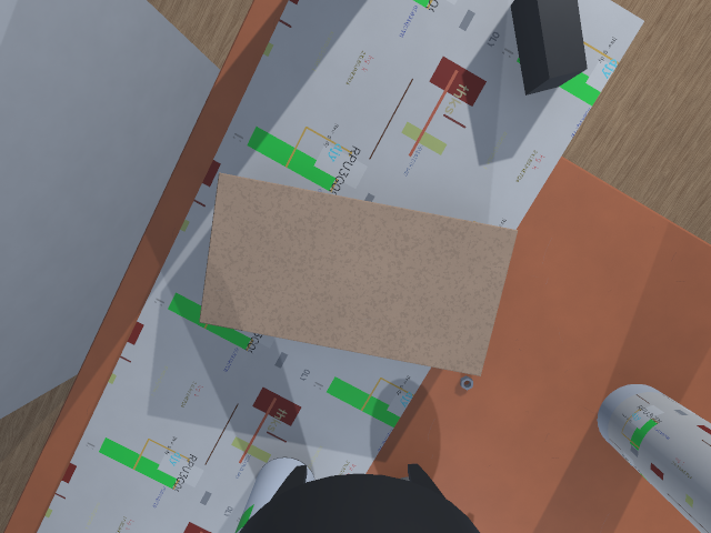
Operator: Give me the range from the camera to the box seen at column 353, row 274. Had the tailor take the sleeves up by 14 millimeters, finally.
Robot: 256 millimeters
